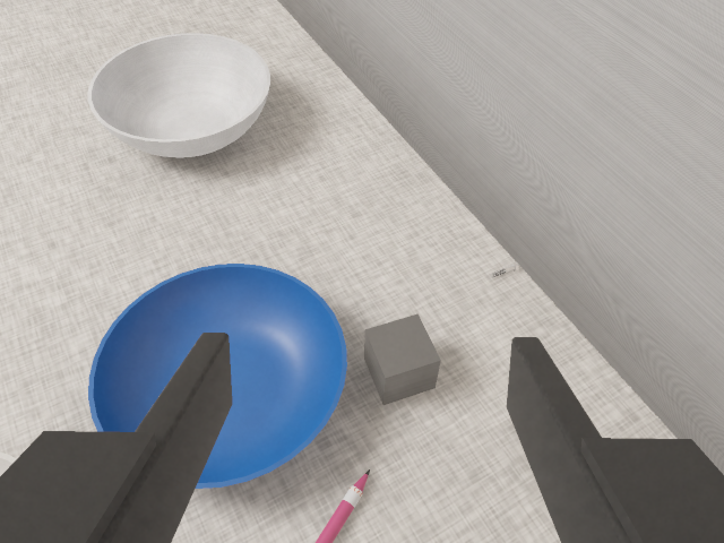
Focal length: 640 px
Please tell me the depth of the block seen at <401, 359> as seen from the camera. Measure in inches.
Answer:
Approximately 15.7 inches
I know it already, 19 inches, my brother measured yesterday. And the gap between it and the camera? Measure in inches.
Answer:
19 inches
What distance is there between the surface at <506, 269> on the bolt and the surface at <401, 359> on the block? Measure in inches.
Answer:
Approximately 6.4 inches
